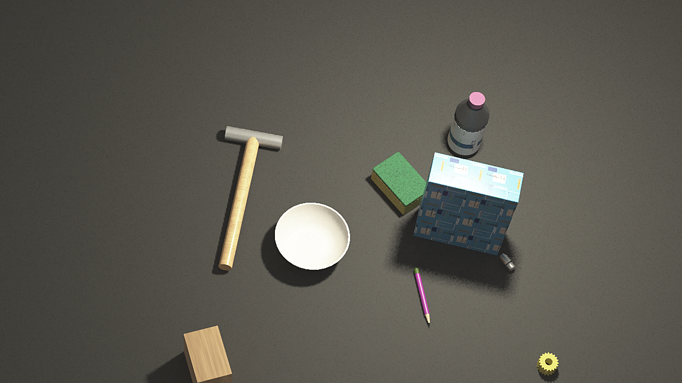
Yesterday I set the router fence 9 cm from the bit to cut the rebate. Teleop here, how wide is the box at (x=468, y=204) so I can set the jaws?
17 cm

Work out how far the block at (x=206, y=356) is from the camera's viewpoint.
258 cm

